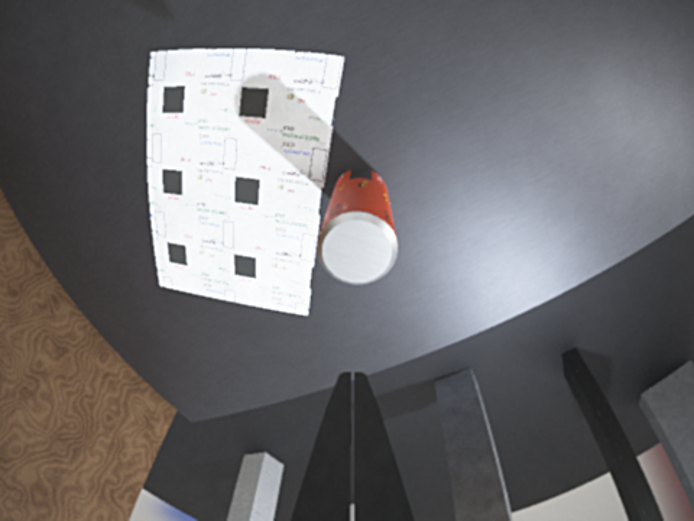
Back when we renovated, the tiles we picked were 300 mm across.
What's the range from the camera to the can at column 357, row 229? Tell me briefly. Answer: 203 mm or so.
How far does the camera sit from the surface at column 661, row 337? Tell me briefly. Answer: Around 1416 mm.
